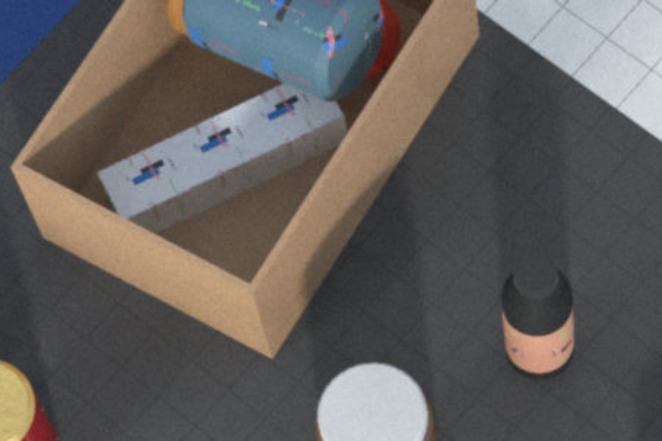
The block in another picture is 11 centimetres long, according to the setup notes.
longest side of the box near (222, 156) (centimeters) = 18
